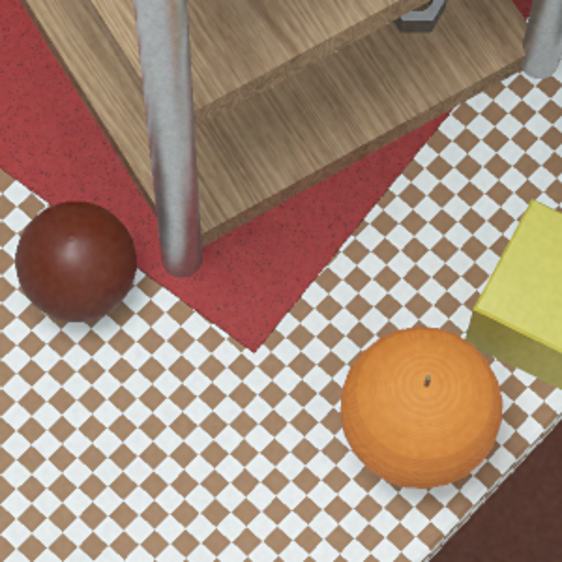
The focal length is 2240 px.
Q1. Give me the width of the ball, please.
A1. 55 millimetres

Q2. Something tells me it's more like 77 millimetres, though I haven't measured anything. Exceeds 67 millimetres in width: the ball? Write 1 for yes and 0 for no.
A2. 0

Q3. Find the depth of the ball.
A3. 1019 millimetres

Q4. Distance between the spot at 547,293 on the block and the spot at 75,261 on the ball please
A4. 216 millimetres

